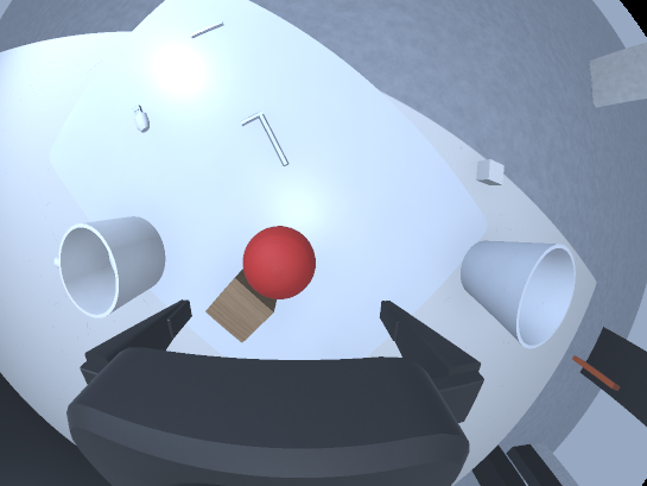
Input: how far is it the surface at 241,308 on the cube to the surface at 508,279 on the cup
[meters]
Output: Straight-line distance, the surface at 241,308 on the cube to the surface at 508,279 on the cup: 0.209 metres.
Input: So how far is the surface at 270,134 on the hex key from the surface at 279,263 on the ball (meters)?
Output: The straight-line distance between the surface at 270,134 on the hex key and the surface at 279,263 on the ball is 0.113 metres.
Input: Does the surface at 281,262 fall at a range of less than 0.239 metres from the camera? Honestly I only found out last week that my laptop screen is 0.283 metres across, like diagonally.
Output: Yes.
